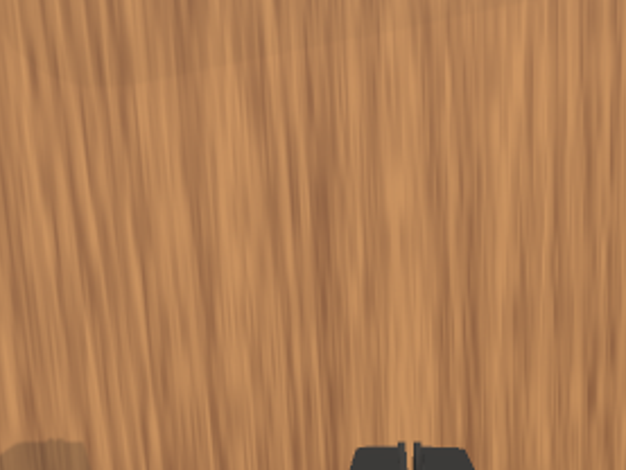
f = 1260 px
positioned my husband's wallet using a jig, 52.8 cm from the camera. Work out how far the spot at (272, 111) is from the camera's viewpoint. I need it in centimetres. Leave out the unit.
20.9
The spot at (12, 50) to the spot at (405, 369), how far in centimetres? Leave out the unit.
9
